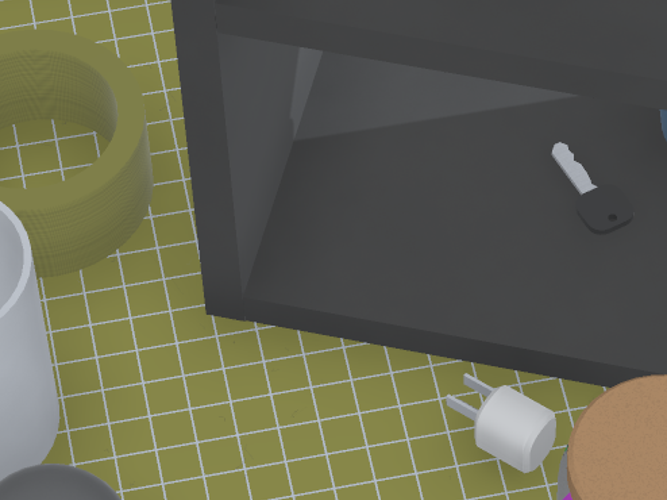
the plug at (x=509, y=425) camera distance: 139 centimetres
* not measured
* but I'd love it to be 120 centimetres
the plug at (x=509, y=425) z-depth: 139 centimetres
